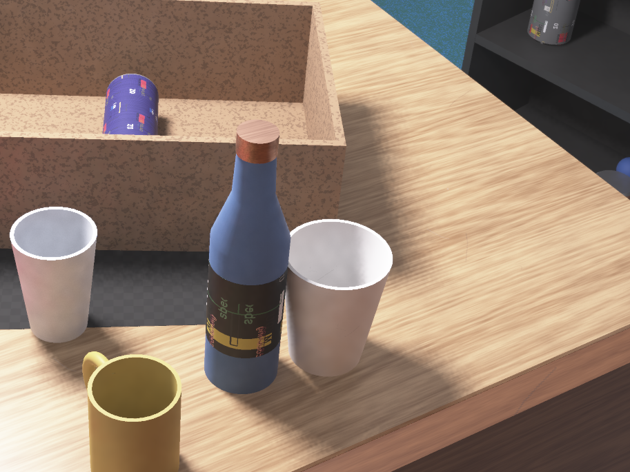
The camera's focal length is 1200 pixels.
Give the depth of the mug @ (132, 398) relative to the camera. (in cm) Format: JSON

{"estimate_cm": 88.7}

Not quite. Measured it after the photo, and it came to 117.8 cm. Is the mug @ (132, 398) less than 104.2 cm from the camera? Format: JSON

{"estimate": false}

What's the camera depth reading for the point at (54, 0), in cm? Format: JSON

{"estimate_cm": 158.5}

